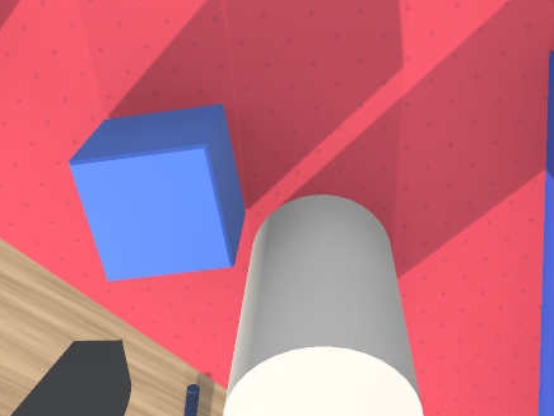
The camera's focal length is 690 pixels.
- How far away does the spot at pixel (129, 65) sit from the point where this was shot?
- 21.2 centimeters
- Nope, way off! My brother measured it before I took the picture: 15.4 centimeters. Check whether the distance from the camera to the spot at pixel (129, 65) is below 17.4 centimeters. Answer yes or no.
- Yes
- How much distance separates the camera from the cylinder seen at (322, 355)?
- 11.1 centimeters
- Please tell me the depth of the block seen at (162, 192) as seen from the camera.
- 13.6 centimeters
